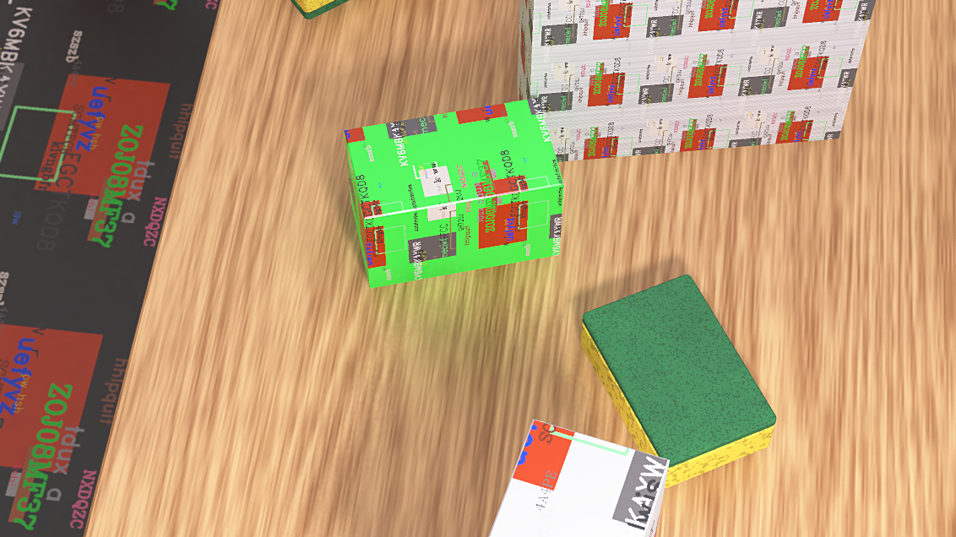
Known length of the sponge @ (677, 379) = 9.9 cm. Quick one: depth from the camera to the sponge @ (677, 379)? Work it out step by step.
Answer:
True size ≈ 9.9 cm (as stated)
Opposite edges: (631, 296), (725, 464)
Size in pixels = √((725 − 631)² + (464 − 296)²) = 193 px
Focal length ≈ 1890 px
Depth = focal length × true size ÷ size in pixels = 1890 × 9.9 ÷ 193 = 96.9 cm
